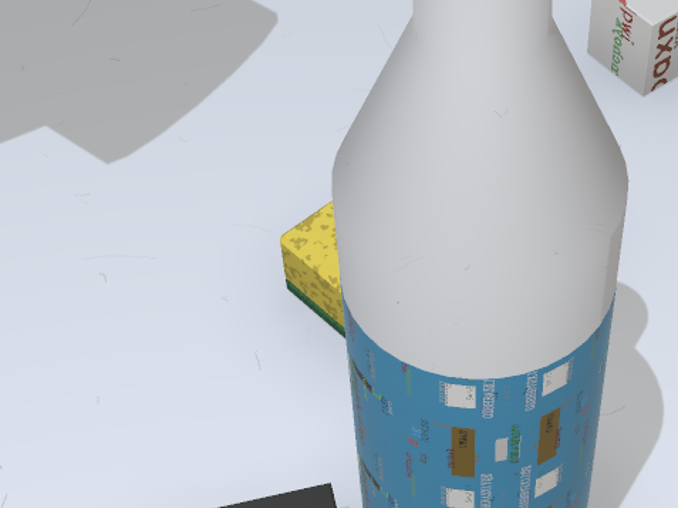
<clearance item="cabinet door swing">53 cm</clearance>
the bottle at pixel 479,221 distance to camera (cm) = 33.6
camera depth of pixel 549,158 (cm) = 33.3
